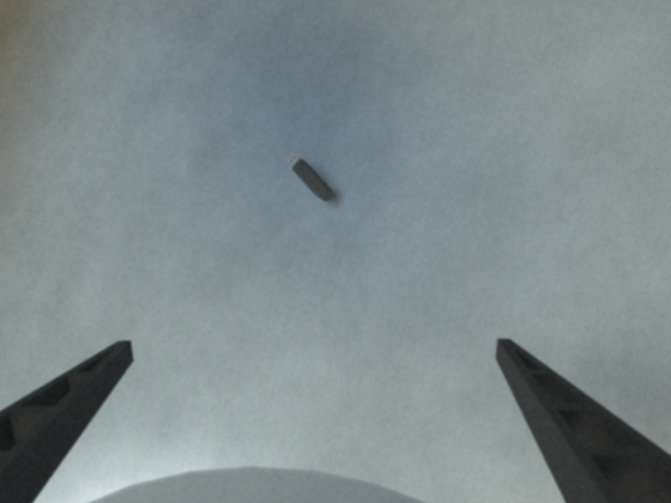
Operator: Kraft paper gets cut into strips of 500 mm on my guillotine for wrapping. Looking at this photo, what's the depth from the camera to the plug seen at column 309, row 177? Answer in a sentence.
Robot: The depth is 406 mm.
